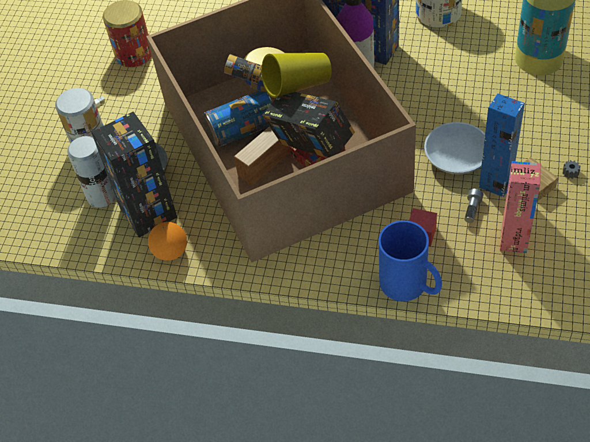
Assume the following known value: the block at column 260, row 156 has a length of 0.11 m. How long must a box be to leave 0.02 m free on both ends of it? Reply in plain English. Going by the figure you gave, it's 0.15 m.
